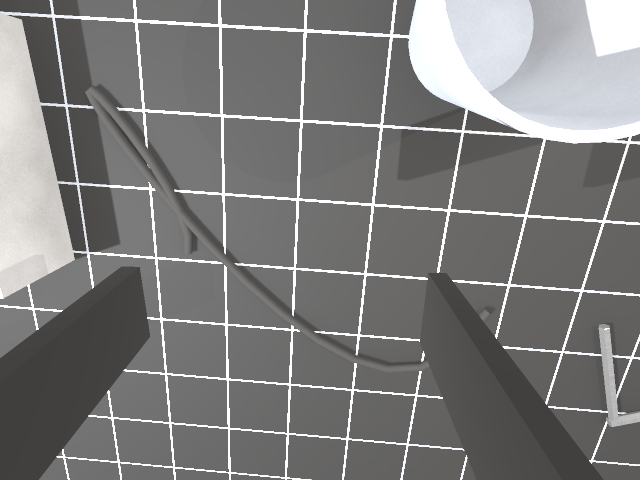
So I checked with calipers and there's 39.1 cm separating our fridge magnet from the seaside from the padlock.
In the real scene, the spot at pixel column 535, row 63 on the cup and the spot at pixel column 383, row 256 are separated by 11.1 cm, point to point.
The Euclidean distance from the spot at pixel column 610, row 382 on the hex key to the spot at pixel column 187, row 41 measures 29.4 cm.
